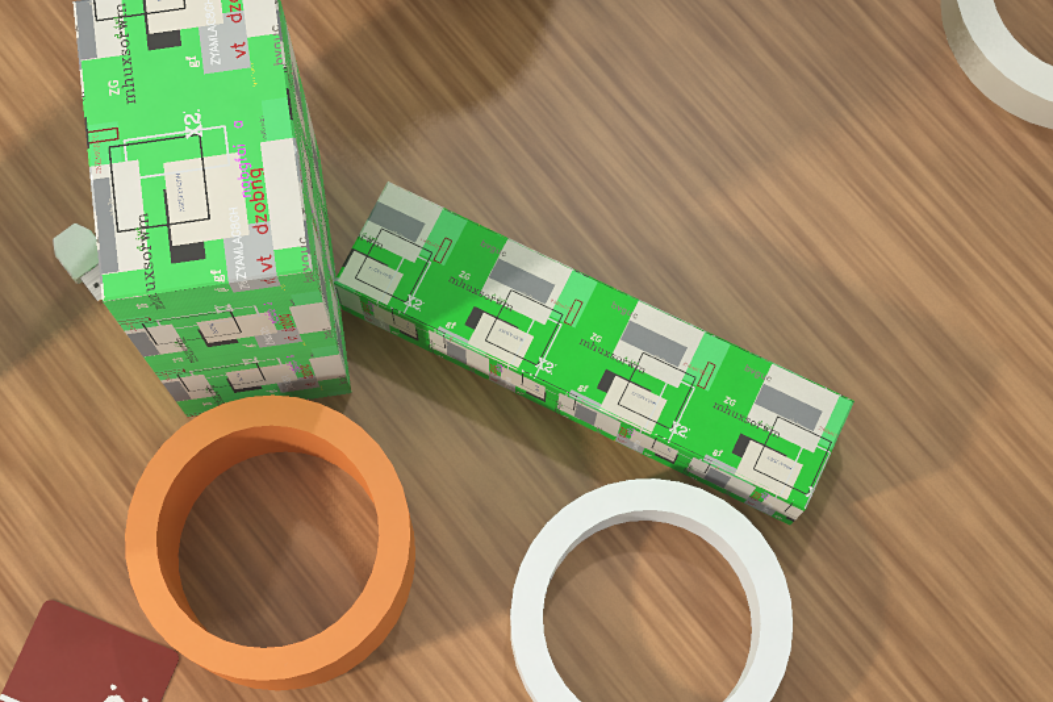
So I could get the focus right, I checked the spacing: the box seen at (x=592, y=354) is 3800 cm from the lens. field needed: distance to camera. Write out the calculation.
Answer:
3800 cm can't be right, so I'll go by the picture.
Actual size: about 18.4 cm
Edges: (358, 239), (825, 464)
Apparent size = sqrt((825 - 358)^2 + (464 - 239)^2) = 518 px
Focal length: about 1930 px
Distance from the camera = focal length * actual size / apparent size = 1930 * 18.4 / 518 = 68.6 cm
